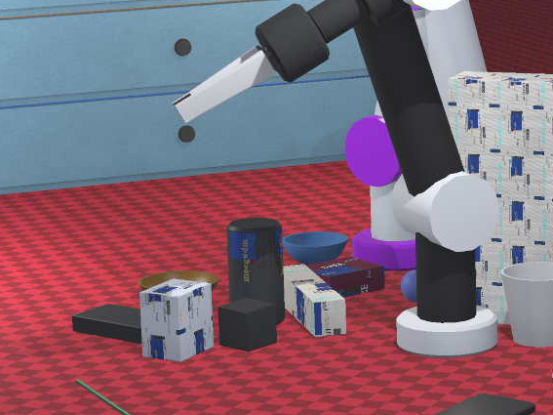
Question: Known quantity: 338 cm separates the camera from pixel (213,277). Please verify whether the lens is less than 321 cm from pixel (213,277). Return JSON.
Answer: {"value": false}

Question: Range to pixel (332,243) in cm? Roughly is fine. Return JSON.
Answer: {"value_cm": 360}

